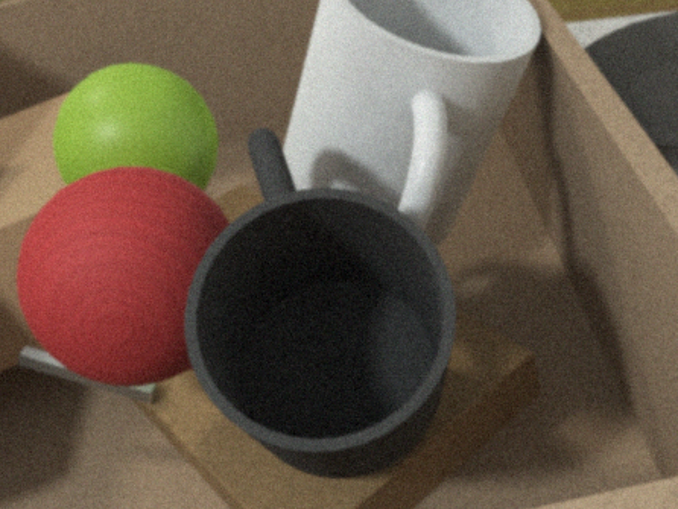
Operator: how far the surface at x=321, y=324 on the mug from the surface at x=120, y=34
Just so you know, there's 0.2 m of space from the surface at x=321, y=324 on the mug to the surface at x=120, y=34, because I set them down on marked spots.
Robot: 0.2 m.
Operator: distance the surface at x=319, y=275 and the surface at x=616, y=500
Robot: 0.12 m.
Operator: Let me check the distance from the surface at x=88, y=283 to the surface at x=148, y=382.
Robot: 0.031 m.
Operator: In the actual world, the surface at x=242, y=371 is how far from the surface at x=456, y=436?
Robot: 0.057 m.
